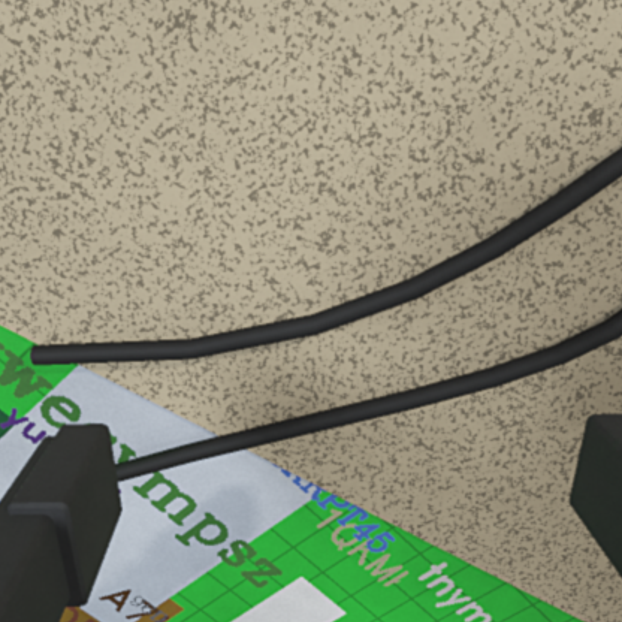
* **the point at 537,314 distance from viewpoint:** 148 millimeters
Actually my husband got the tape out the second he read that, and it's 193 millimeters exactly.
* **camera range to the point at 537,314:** 193 millimeters
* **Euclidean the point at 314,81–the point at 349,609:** 217 millimeters
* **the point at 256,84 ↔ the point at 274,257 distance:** 52 millimeters
